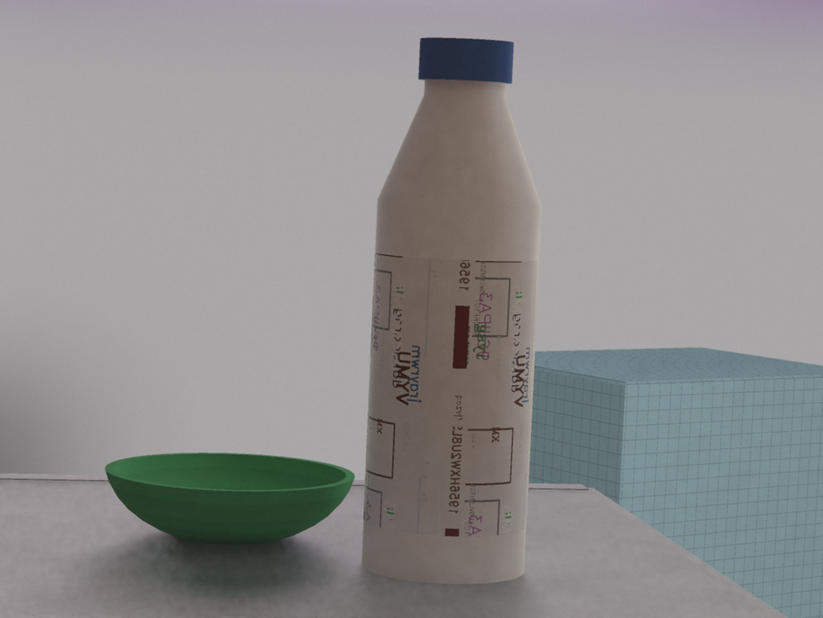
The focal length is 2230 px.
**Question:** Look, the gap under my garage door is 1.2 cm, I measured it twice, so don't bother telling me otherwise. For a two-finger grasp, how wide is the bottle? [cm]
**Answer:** Approx. 5.2 cm

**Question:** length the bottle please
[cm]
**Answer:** Approx. 17 cm

